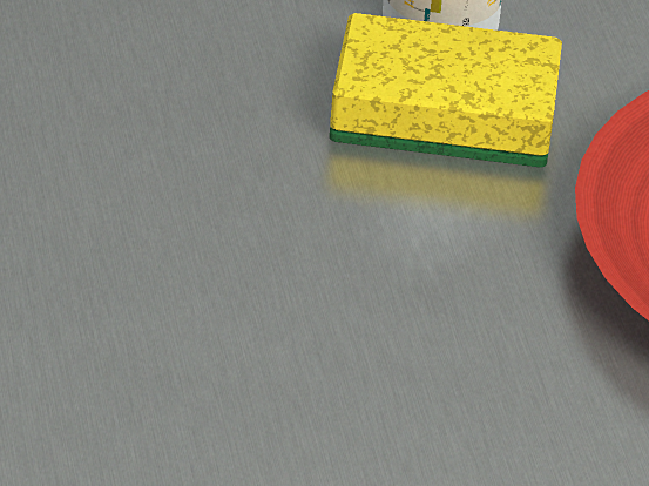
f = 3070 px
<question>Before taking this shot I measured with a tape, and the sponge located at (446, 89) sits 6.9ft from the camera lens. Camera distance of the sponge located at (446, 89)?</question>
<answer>The camera is 6.9ft from the sponge located at (446, 89).</answer>
